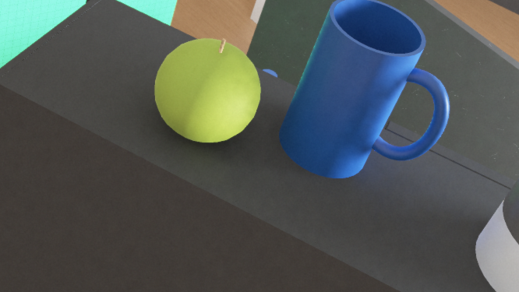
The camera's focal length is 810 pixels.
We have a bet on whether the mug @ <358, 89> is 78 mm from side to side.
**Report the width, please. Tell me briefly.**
The physical width of the mug @ <358, 89> comes out to 100 mm.

